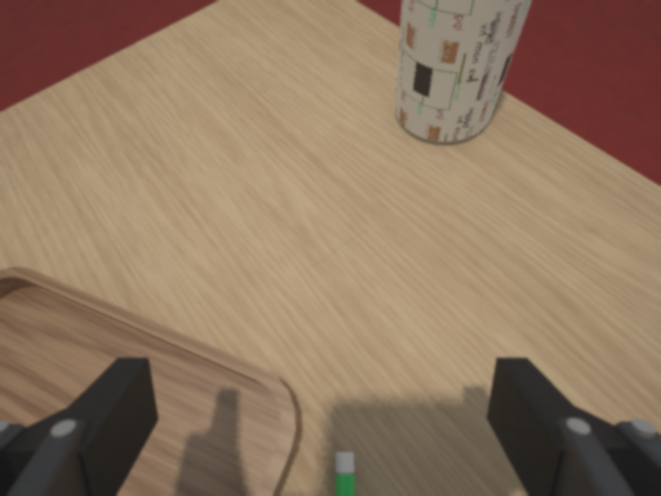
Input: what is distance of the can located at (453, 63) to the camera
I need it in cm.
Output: 21.1
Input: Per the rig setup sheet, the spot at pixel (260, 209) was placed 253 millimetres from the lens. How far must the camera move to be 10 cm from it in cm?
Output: 15.3
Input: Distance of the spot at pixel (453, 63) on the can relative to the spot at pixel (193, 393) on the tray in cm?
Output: 21.8
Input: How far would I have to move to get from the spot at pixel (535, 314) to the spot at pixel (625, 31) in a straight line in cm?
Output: 183.9
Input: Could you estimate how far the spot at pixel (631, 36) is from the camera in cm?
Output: 147.4
